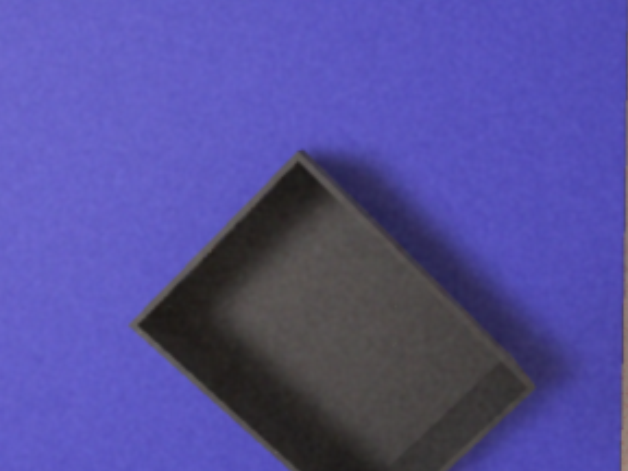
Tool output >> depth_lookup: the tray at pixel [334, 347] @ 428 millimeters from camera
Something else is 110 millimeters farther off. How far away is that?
That would be 538 millimeters.

